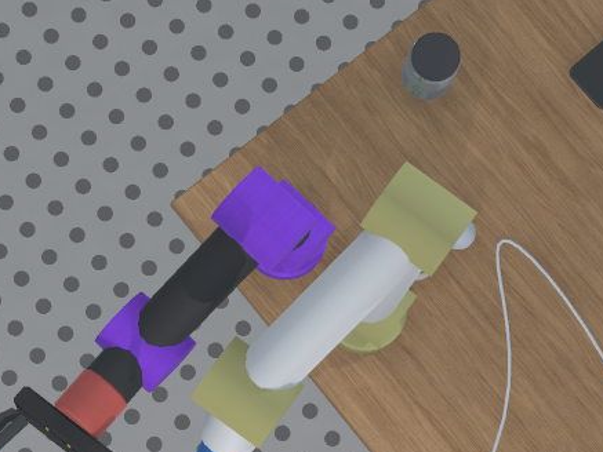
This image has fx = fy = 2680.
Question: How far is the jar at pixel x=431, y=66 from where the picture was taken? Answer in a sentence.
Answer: The camera is 3.36m from the jar at pixel x=431, y=66.

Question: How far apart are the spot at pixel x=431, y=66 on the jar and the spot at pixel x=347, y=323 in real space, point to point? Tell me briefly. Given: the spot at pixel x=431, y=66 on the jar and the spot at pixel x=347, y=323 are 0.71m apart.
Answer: Using the given value, 0.71m.

